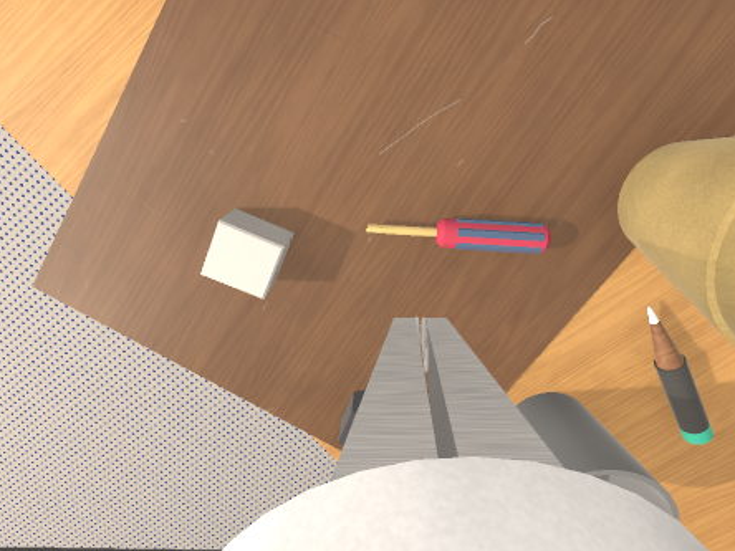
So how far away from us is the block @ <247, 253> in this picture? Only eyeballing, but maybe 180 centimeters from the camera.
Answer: 23 centimeters
